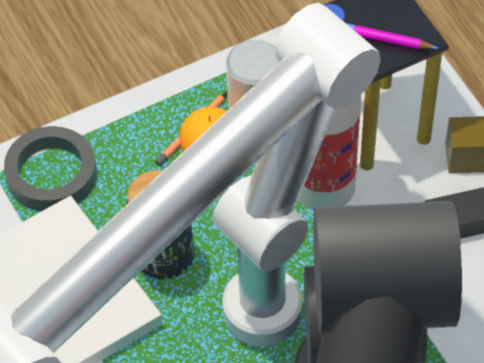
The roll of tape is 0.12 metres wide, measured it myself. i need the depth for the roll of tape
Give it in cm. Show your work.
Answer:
Real size ≈ 12.0 cm, as given
Edge pixels: (6, 176), (94, 157)
Size in pixels = √((94 − 6)² + (176 − 157)²) = 90 px
Focal length ≈ 1570 px
Depth = focal length × real size / size in pixels = 1570 × 12.0 / 90 = 209.3 cm
